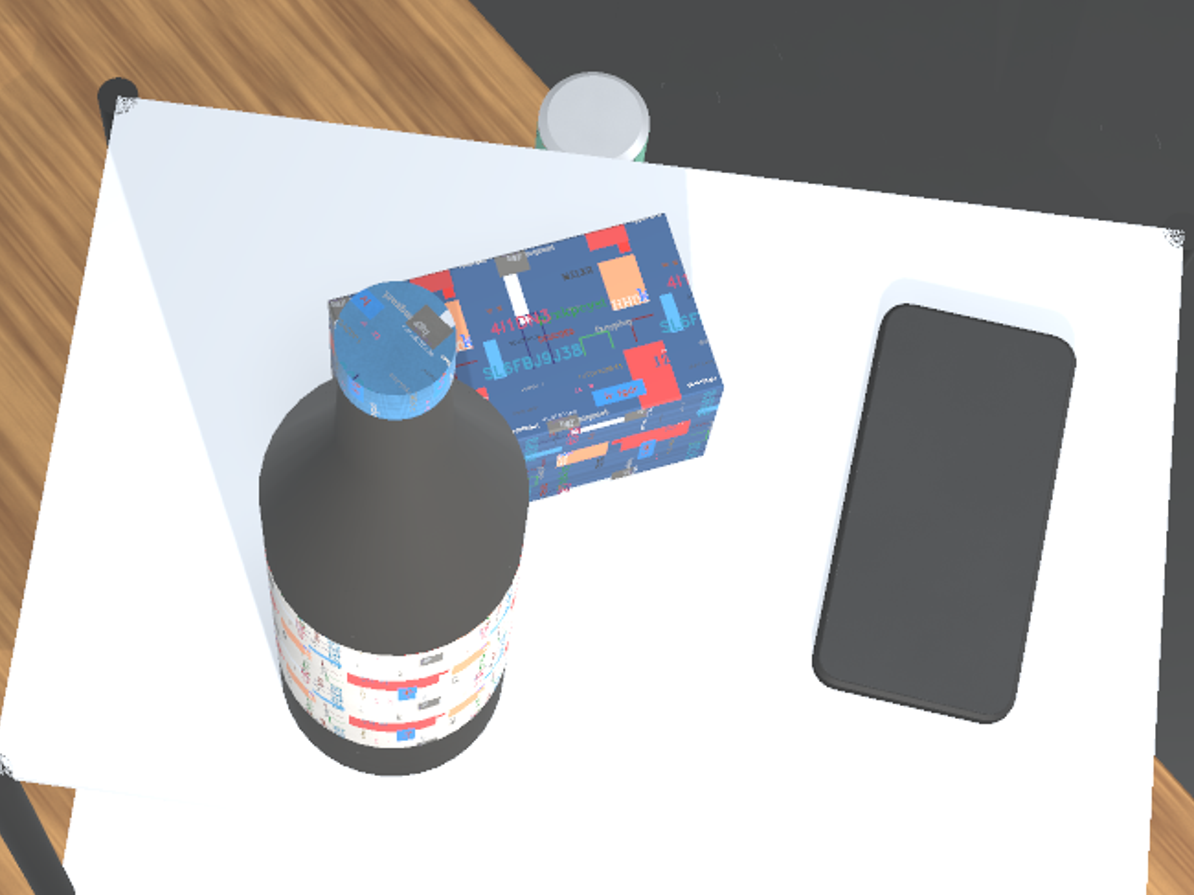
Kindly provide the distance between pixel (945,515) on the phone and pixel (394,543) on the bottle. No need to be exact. 29 cm.
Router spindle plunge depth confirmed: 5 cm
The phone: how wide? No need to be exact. 7 cm.
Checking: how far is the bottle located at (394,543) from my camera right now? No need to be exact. 79 cm.
